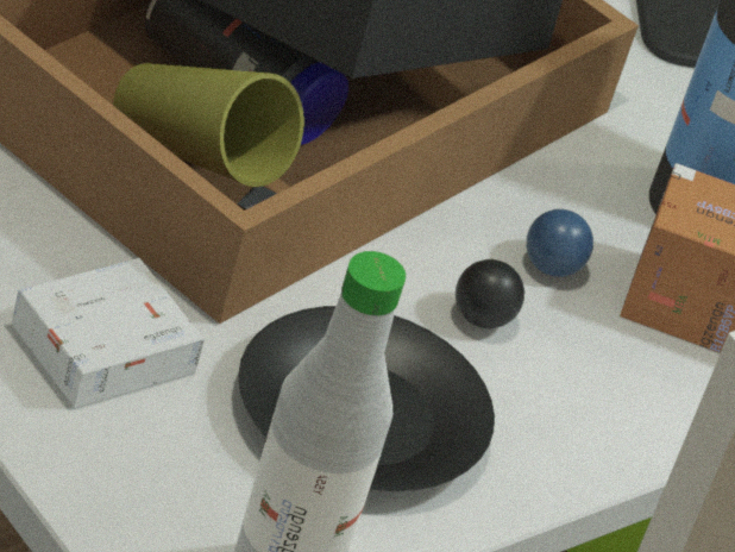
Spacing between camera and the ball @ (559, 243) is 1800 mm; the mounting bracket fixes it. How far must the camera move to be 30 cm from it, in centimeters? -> 150 cm.
